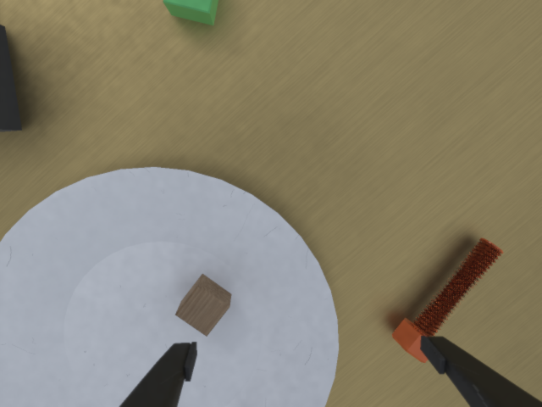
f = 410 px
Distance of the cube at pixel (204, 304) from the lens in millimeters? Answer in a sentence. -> Along the camera's viewing axis, the cube at pixel (204, 304) is 241 mm out.
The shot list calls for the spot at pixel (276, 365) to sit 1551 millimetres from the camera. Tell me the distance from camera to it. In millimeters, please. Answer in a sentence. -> In camera coordinates, the spot at pixel (276, 365) has a depth of 269 mm.
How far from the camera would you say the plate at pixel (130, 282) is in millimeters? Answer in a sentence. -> Seen from the camera, the plate at pixel (130, 282) lies at a depth of 261 mm.
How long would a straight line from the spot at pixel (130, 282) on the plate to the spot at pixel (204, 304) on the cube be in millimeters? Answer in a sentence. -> Taking depth into account, the spot at pixel (130, 282) on the plate and the spot at pixel (204, 304) on the cube are 54 mm apart.
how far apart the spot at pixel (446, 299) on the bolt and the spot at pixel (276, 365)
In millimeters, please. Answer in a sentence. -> Going straight from the spot at pixel (446, 299) on the bolt to the spot at pixel (276, 365) covers 115 mm.
